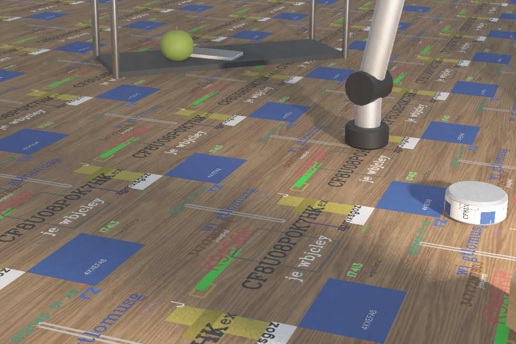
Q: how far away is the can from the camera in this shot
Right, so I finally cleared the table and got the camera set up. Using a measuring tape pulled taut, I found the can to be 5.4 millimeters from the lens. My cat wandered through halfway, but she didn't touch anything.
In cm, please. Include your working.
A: 5.4 millimeters can't be right, so I'll go by the picture.
Physical size ≈ 8.2 cm
Edge pixels: (445, 200), (506, 206)
Size in pixels = √((506 − 445)² + (206 − 200)²) = 61 px
Focal length ≈ 820 px
Depth = focal length × physical size / size in pixels = 820 × 8.2 / 61 = 110.2 cm
